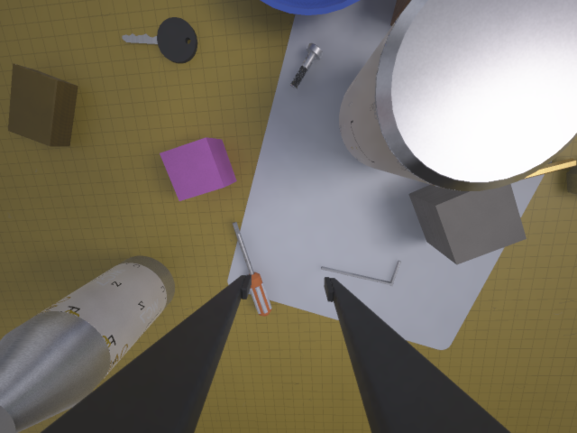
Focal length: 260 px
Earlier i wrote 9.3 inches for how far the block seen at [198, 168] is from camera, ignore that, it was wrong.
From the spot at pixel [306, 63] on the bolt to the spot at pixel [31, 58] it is 8.1 inches.
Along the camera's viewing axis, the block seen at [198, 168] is 6.9 inches out.
